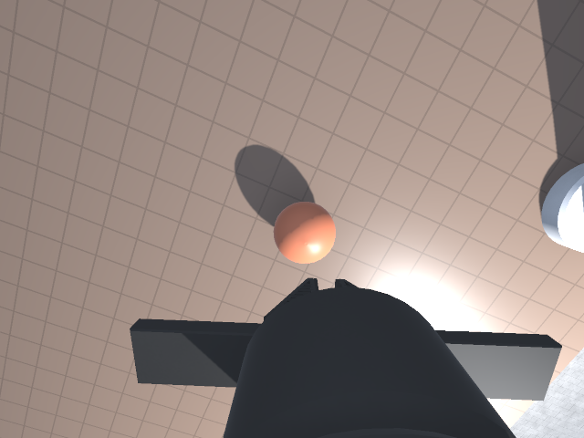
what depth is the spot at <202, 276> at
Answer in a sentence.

Its depth is about 0.28 metres.

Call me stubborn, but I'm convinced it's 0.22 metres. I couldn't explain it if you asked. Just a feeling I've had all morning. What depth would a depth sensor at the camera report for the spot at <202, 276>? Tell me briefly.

Around 0.28 metres.

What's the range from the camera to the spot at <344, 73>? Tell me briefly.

0.23 metres from the camera.

